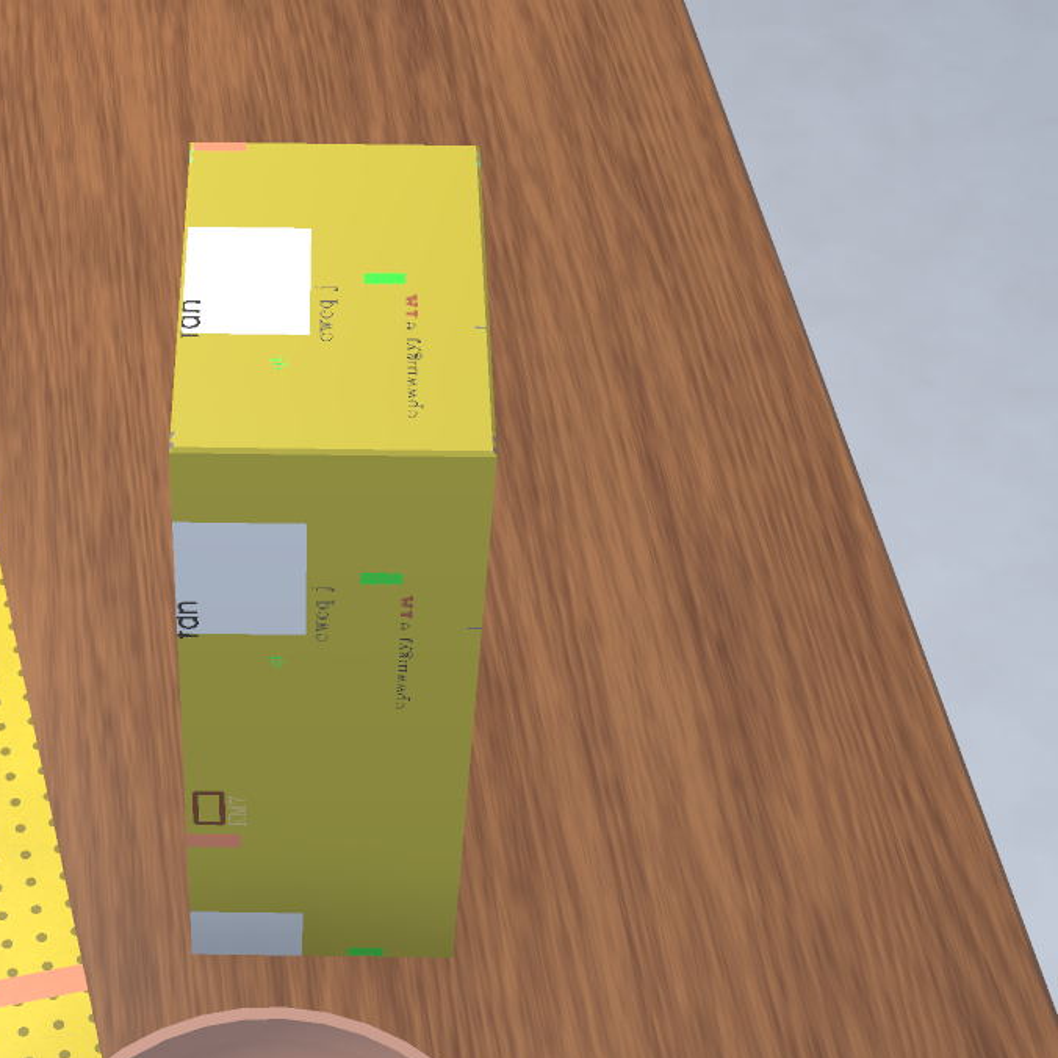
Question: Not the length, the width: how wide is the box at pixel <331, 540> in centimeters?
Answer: My estimate is 6 cm.

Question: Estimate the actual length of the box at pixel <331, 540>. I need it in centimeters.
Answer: It's 18.8 cm long.

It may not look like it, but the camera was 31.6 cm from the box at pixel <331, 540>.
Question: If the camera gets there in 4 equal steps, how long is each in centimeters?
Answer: That would be 7.9 cm.

